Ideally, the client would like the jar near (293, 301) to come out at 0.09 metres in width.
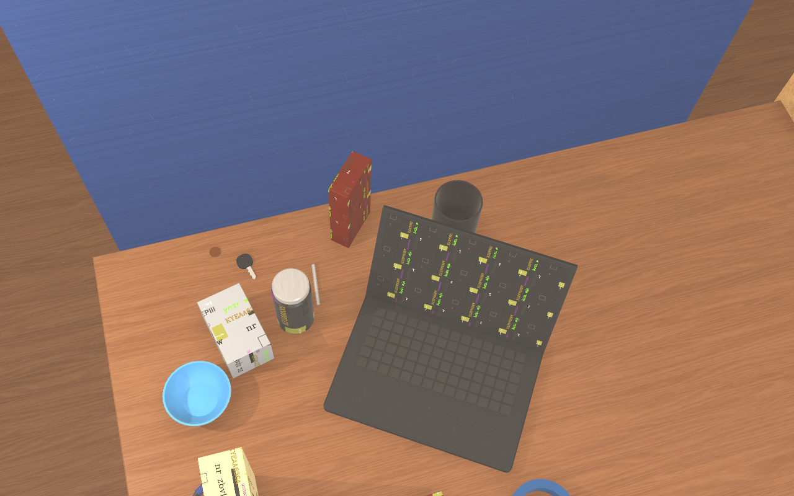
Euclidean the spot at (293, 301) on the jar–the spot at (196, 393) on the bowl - 0.23 metres
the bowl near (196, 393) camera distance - 1.42 metres
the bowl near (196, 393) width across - 0.11 metres
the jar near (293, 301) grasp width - 0.06 metres
